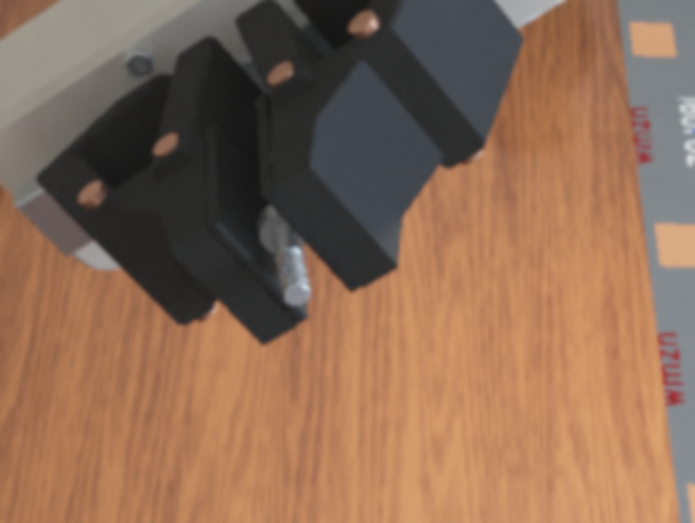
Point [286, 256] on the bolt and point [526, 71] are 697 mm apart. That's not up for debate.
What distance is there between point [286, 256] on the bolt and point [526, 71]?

697 mm

